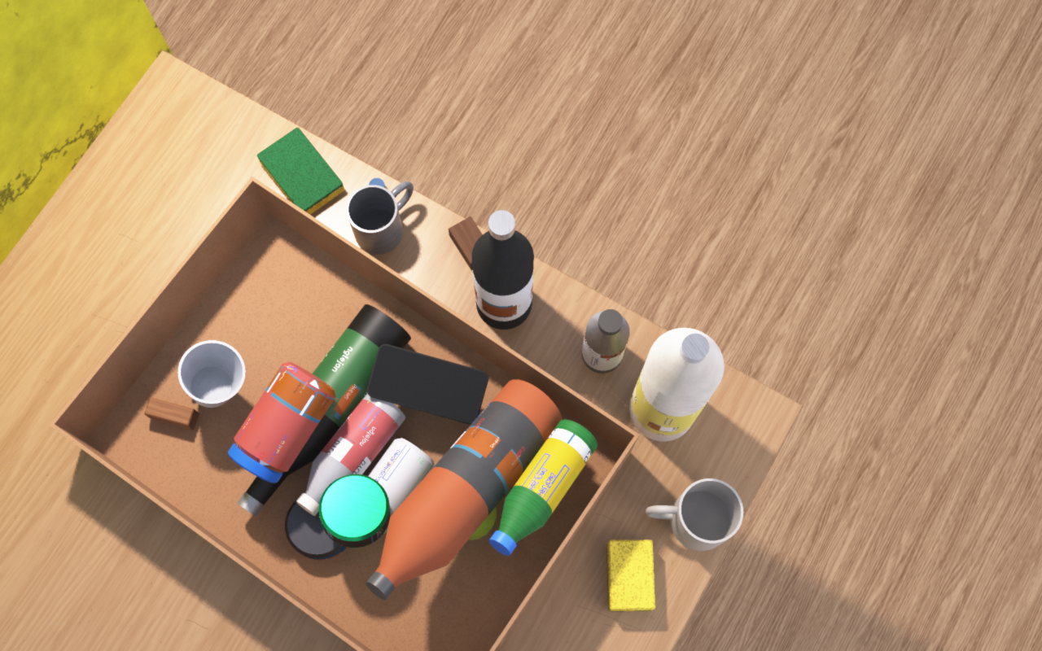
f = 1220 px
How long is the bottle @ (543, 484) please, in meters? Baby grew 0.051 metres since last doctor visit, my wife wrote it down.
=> 0.18 metres.
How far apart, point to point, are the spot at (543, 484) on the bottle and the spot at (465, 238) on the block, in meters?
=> 0.39 metres.
